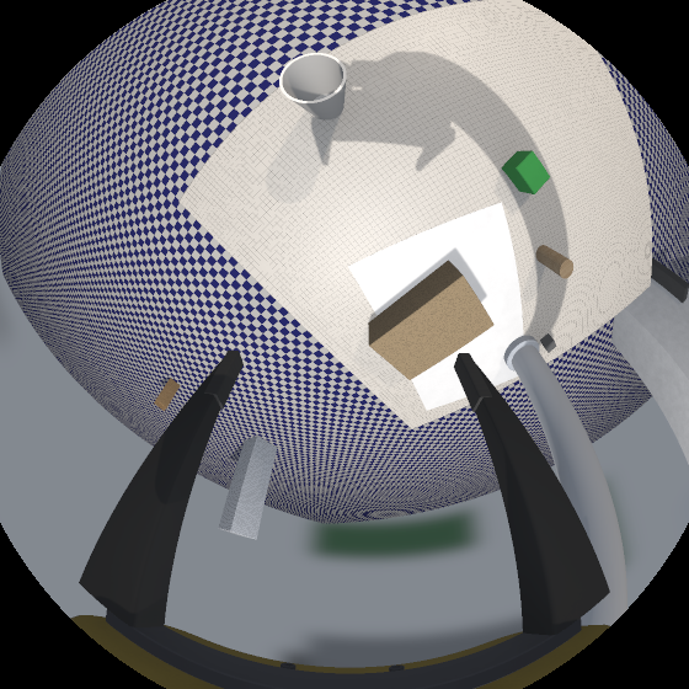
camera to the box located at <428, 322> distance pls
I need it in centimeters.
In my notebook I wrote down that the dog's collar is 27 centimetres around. 34.3 cm.
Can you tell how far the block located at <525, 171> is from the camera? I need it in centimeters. 20.1 cm.
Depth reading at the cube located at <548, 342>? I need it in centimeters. 39.8 cm.
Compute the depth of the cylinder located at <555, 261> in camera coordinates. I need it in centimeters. 26.3 cm.
